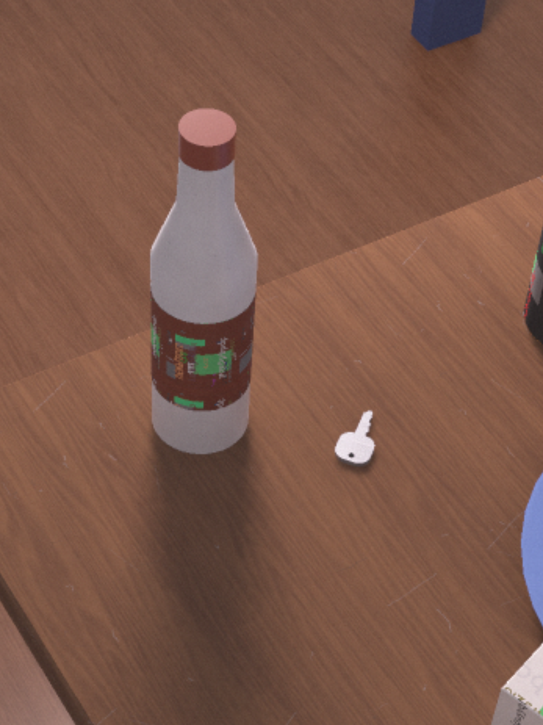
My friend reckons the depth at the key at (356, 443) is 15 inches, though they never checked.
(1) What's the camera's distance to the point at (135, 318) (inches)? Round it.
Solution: 95 inches
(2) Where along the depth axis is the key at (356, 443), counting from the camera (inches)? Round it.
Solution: 42 inches
